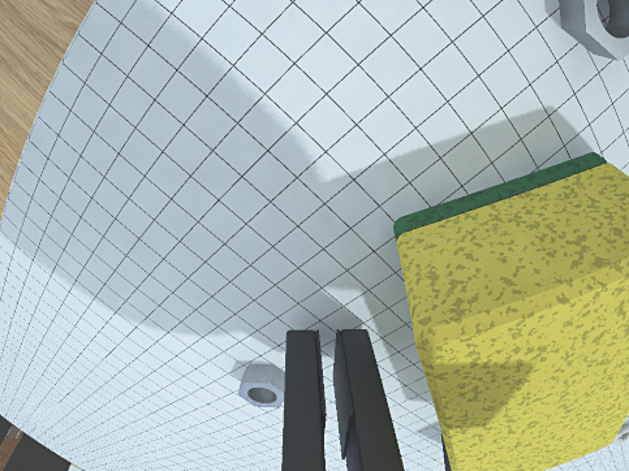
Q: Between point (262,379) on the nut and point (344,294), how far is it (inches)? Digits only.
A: 1.7
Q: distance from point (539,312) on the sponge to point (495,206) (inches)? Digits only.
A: 1.2
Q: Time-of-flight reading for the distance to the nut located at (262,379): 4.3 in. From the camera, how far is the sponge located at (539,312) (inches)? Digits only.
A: 1.9
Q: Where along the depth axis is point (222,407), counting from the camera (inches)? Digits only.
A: 5.3
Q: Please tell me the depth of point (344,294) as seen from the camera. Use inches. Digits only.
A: 3.8
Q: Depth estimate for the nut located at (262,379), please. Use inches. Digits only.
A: 4.3
